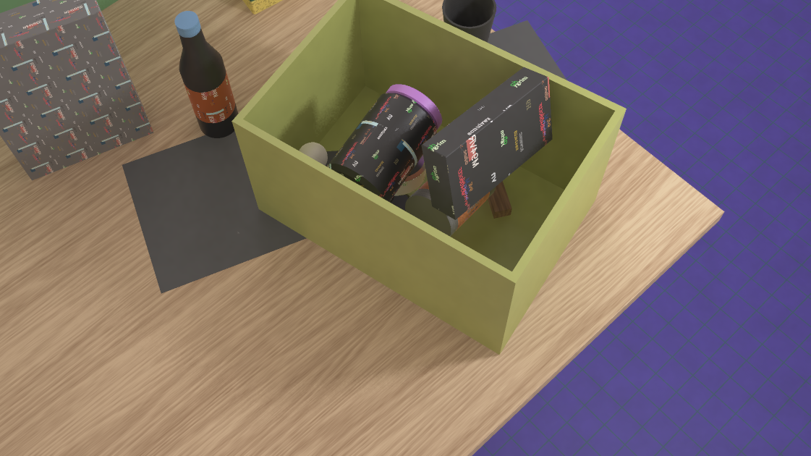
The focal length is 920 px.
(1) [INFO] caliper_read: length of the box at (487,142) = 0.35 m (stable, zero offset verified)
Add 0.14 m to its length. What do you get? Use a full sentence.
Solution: That comes to 0.49 m.
